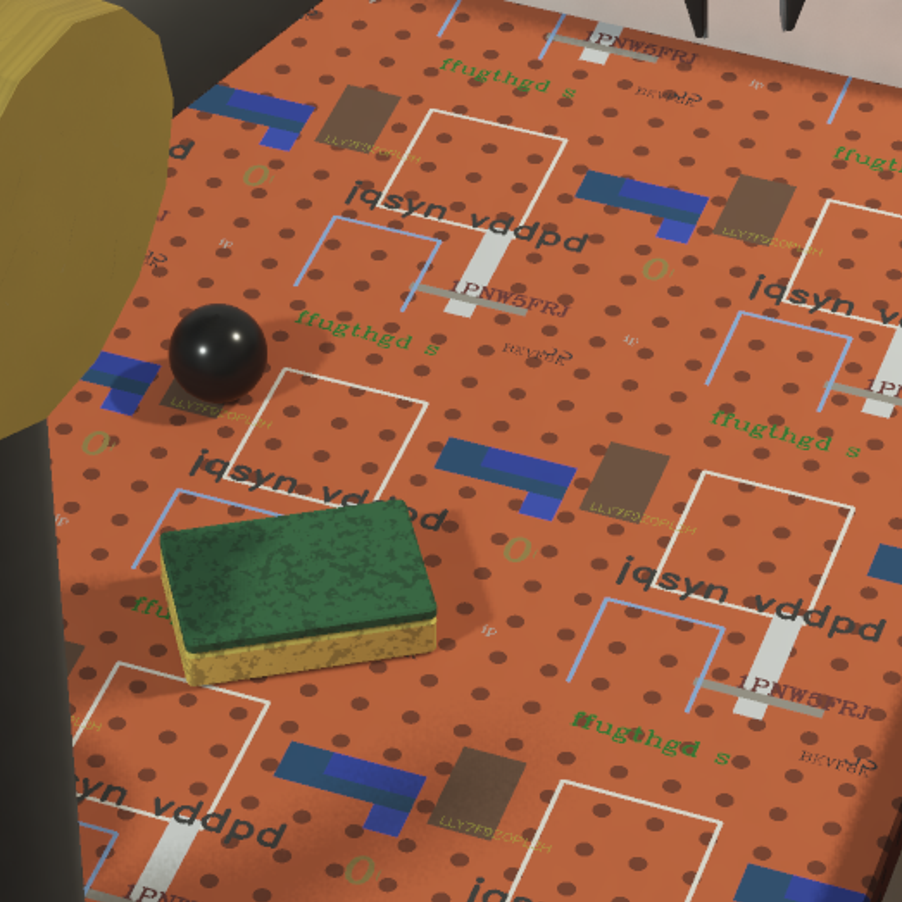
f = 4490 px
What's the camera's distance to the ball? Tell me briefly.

Estimated at 5.8 feet.

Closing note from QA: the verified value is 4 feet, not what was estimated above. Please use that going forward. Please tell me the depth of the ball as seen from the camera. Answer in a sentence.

It's 4 feet away.

